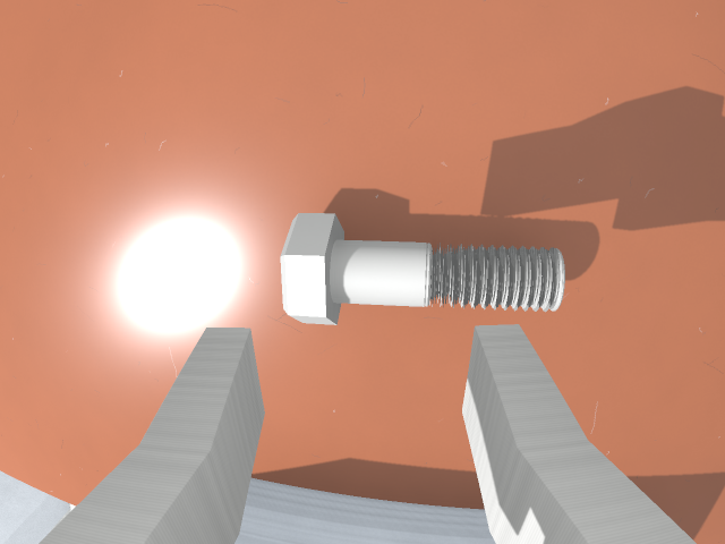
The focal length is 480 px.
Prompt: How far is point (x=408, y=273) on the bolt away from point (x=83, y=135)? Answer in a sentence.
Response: Measured point to point, point (x=408, y=273) on the bolt and point (x=83, y=135) are 13.8 cm apart.

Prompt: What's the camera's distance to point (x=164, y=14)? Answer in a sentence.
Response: The distance from the camera to point (x=164, y=14) is 14.4 cm.

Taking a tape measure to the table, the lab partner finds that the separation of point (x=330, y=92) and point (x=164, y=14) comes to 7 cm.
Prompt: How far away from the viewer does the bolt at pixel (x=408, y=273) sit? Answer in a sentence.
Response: The z-distance from the camera to the bolt at pixel (x=408, y=273) is 13.3 cm.

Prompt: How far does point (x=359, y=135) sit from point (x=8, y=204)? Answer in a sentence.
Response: Taking depth into account, point (x=8, y=204) and point (x=359, y=135) are 16.5 cm apart.

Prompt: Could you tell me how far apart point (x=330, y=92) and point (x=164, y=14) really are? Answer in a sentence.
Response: The Euclidean distance from point (x=330, y=92) to point (x=164, y=14) measures 7 cm.

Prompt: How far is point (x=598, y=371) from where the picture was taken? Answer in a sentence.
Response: The depth of point (x=598, y=371) is 16 cm.

